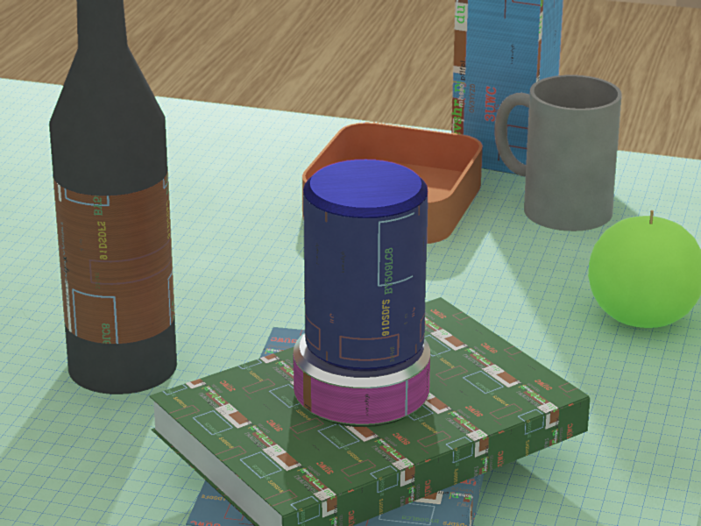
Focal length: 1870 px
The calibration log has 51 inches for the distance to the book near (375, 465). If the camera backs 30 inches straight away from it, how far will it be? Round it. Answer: 81 inches
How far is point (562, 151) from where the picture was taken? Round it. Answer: 68 inches
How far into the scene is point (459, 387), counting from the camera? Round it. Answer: 55 inches
